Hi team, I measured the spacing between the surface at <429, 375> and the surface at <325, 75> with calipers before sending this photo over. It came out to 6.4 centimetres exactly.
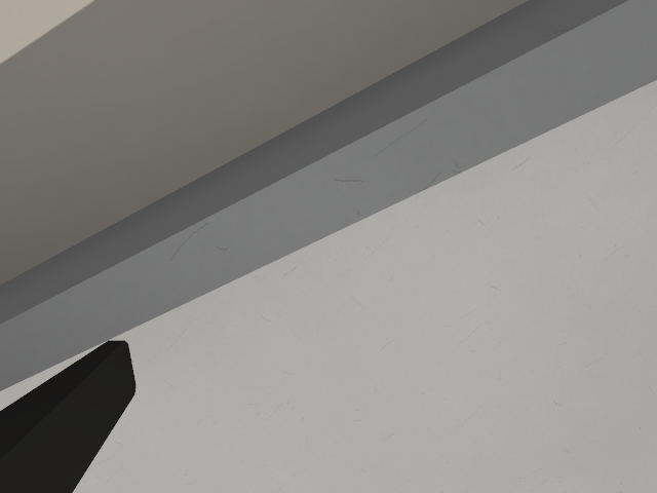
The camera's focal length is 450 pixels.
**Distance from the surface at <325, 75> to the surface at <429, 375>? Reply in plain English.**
A straight line from the surface at <429, 375> to the surface at <325, 75> would be 6.4 centimetres long.

